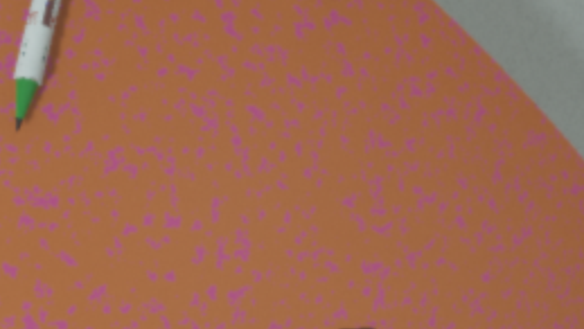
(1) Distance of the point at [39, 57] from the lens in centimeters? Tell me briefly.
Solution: Maybe 33.7 cm.
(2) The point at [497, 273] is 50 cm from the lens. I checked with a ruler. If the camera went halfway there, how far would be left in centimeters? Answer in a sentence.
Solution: It works out to 25 cm.
